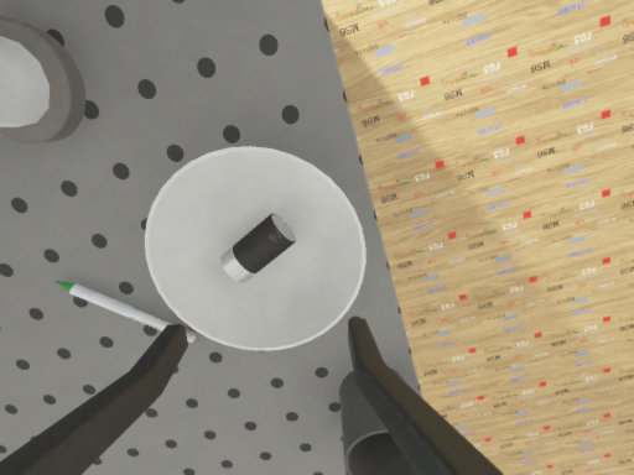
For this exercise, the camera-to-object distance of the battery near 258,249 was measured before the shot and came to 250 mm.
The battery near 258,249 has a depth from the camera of 250 mm.
